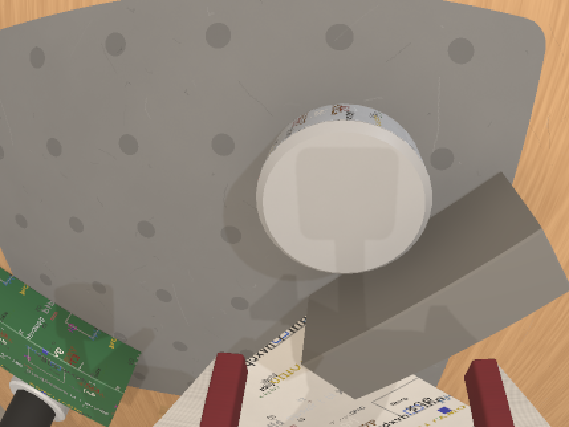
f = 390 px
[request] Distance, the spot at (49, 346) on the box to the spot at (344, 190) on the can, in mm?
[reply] They're about 275 millimeters apart.
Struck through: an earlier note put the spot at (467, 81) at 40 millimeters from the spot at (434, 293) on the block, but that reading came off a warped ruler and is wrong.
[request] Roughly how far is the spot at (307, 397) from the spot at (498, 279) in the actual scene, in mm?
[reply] Straight line: 231 millimeters.
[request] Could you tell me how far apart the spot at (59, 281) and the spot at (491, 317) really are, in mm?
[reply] 320 millimeters or so.
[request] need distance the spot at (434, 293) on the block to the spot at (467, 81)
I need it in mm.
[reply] Just about 107 millimeters.
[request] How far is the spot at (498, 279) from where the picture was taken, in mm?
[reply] Around 160 millimeters.
